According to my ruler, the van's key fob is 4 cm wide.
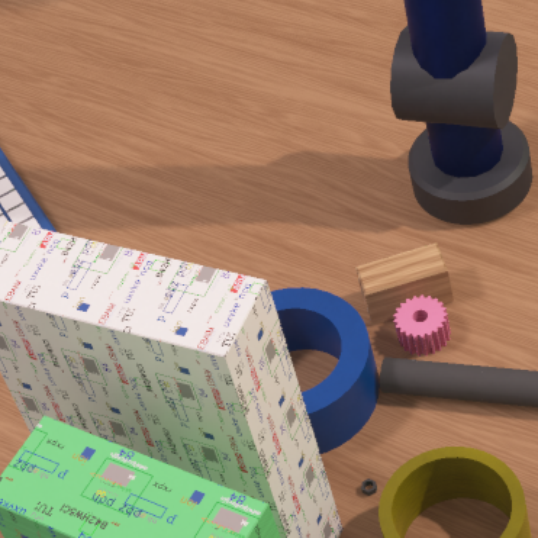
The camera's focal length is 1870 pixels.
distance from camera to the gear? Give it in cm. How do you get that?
Actual span: about 3.7 cm
Opposite edges: (396, 331), (447, 320)
Span in the image = sqrt((447 - 396)^2 + (331 - 320)^2) = 52 px
Distance from the camera = focal length * actual span / span in the image = 1870 * 3.7 / 52 = 133.1 cm
